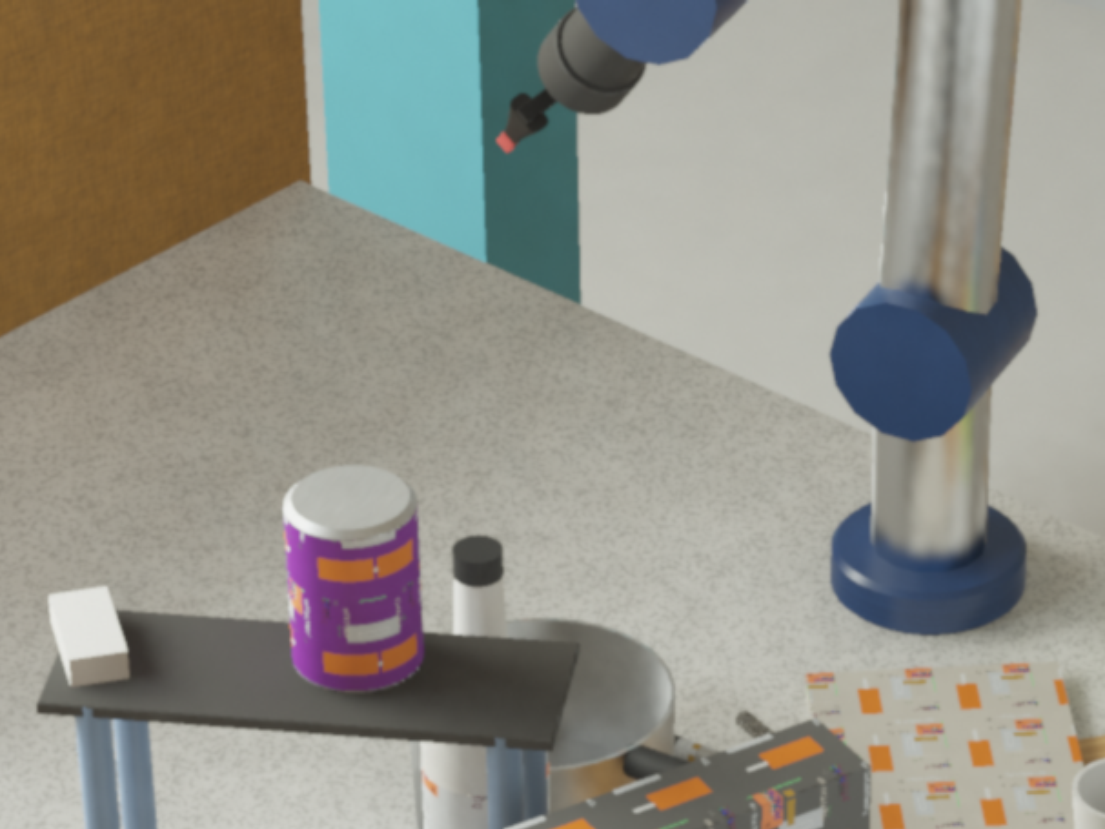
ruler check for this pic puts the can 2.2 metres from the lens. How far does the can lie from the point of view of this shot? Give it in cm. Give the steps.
Depth = 220.0 cm (from the question)
So the depth is 220.0 cm.
